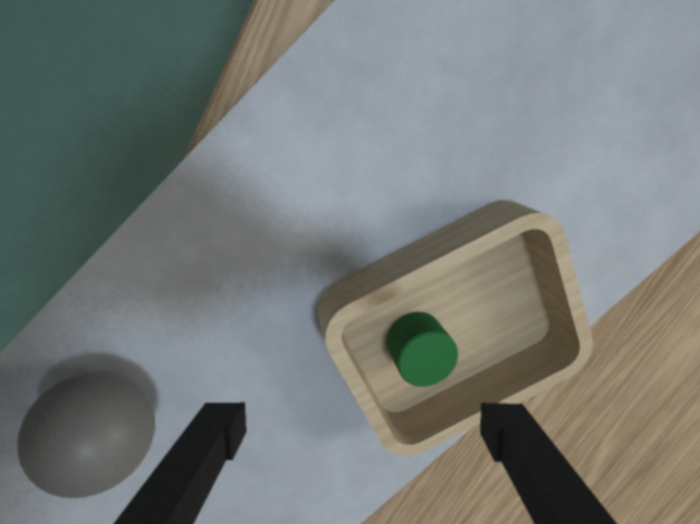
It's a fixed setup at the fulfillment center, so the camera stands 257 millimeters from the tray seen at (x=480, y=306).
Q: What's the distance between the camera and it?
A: 257 millimeters.
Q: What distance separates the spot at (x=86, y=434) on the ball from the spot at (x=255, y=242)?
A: 111 millimeters.
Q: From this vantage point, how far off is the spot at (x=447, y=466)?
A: 304 millimeters.
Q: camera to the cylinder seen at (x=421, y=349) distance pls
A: 229 millimeters.
